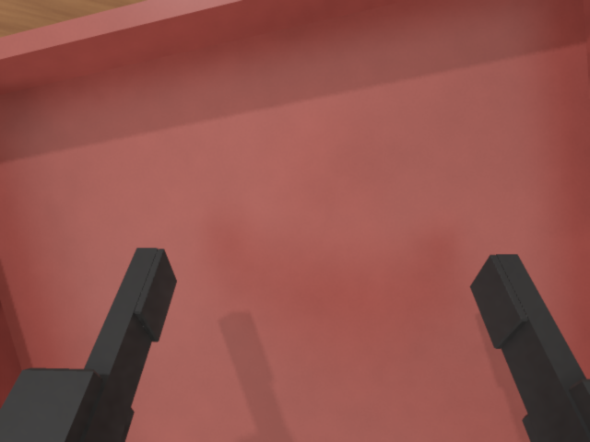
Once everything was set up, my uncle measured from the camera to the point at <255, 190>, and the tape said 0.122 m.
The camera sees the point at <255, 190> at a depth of 0.122 m.
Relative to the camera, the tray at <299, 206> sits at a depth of 0.121 m.
